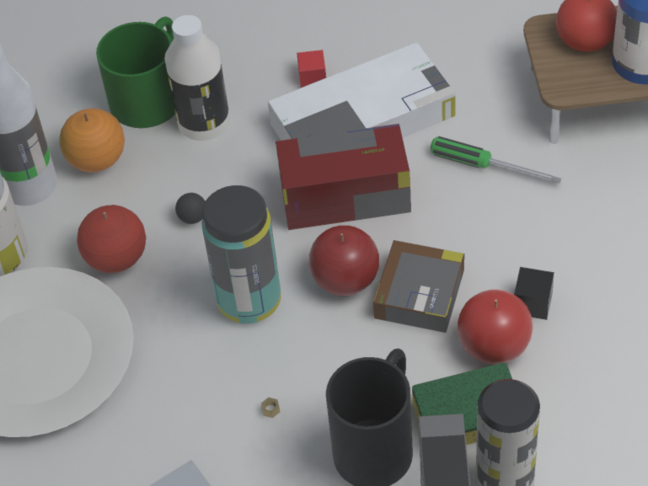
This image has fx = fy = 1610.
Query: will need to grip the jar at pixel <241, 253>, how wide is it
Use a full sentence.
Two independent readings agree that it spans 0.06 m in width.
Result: Measured across, the jar at pixel <241, 253> comes to 0.06 m.
